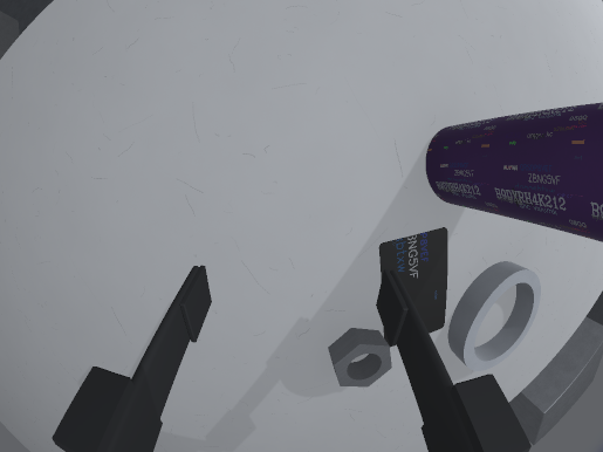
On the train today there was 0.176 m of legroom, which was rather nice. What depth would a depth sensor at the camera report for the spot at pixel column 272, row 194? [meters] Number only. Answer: 0.152
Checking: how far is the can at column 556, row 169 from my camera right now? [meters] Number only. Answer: 0.063
